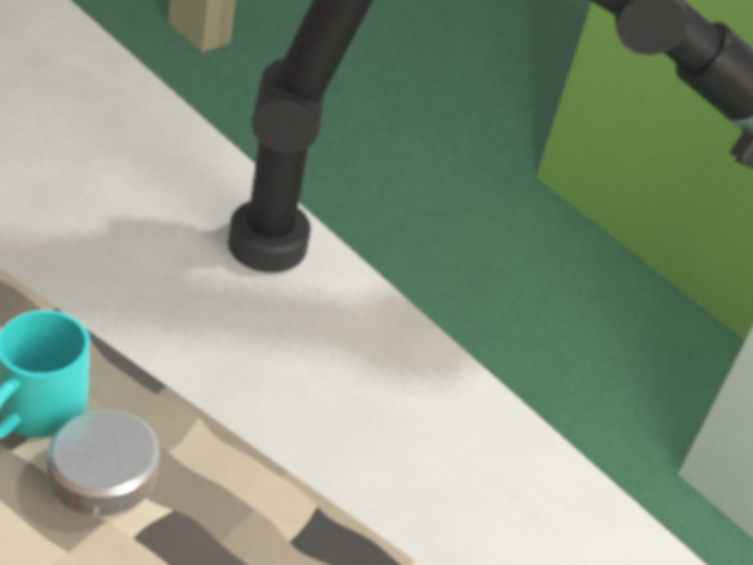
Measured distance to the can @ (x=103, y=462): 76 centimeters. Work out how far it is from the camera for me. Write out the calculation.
Distance ≈ 76.0 cm (given)
Answer: 76.0 cm
